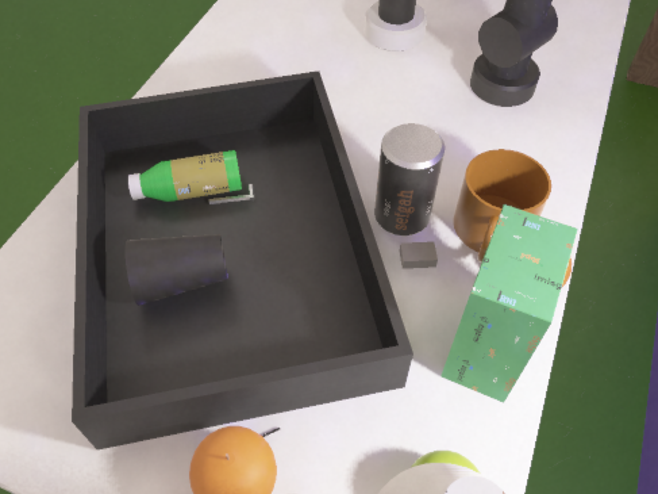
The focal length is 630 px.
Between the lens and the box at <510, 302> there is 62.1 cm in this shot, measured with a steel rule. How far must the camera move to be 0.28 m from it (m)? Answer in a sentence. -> Going by the figure you gave, it's 0.341 m.
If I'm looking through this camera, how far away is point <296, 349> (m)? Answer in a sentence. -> That's 0.808 m.
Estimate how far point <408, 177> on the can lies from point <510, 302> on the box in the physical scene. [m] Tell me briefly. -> 0.248 m
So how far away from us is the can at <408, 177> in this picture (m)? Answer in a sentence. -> It's 0.81 m away.
